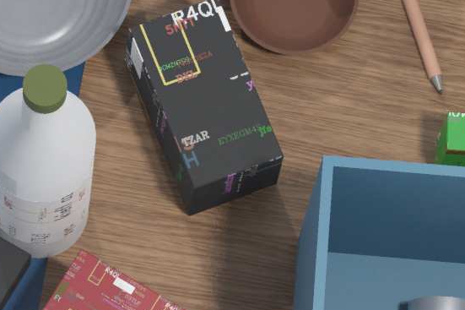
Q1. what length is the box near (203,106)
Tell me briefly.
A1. That's around 0.15 m.

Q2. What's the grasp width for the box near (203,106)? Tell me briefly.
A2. Close to 0.08 m.

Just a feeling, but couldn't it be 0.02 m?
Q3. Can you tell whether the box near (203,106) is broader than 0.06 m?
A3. Yes

